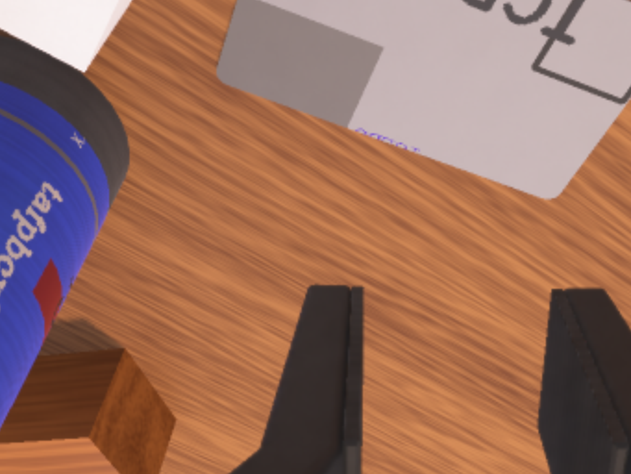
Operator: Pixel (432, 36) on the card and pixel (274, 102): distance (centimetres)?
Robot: 4.1
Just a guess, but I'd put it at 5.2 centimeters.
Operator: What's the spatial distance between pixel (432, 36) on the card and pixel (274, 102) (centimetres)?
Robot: 4.1
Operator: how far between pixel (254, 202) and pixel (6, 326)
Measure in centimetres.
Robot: 7.4
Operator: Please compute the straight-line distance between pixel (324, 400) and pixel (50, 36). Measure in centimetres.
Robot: 8.4
